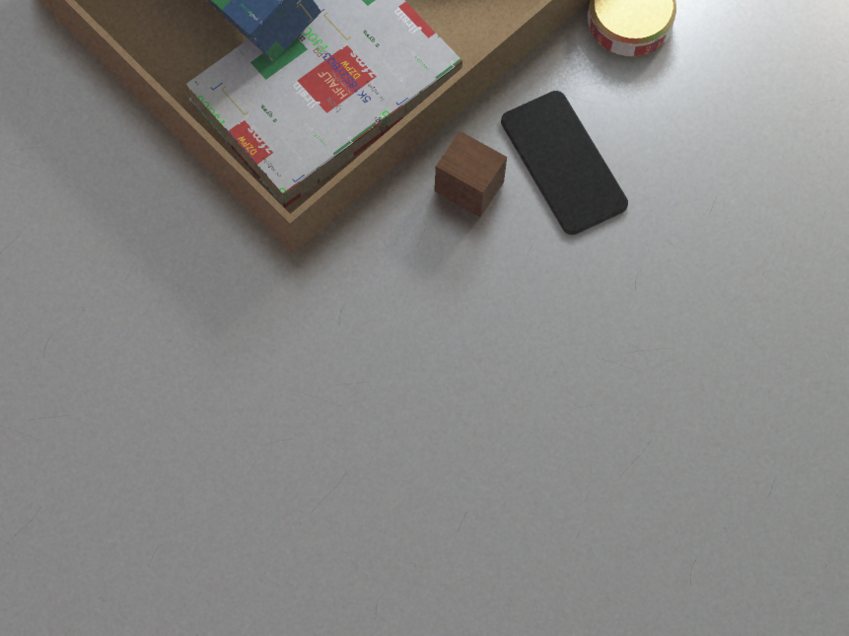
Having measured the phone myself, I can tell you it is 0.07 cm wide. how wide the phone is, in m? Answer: 0.07 cm can't be right. It looks like about 0.07 m.
